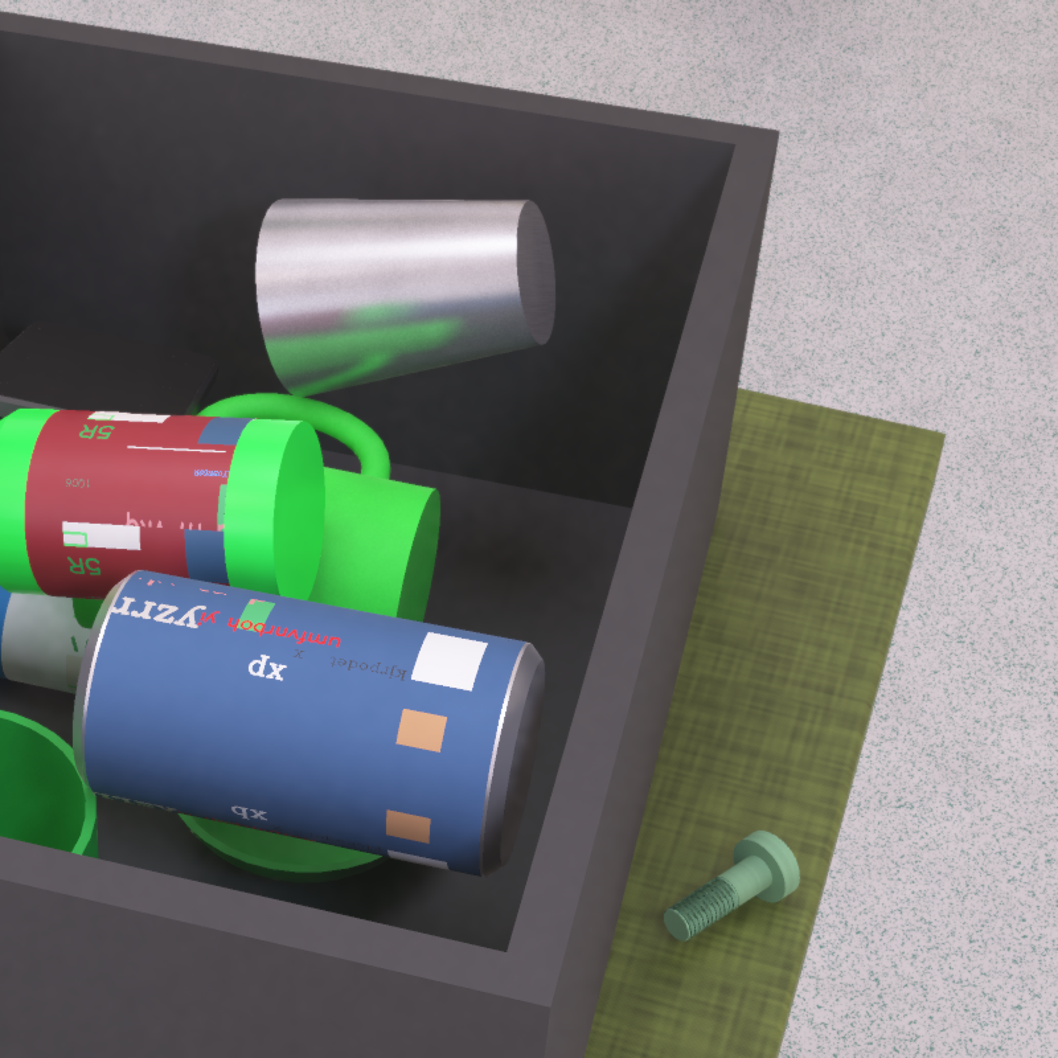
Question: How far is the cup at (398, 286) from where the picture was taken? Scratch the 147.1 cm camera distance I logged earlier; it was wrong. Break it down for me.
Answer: Real size ≈ 10.0 cm
Opposite edges: (257, 297), (554, 297)
Size in the image = 554 - 257 = 297 px
Focal length ≈ 2590 px
Distance from the camera = focal length * real size / size in the image = 2590 * 10.0 / 297 = 87.2 cm
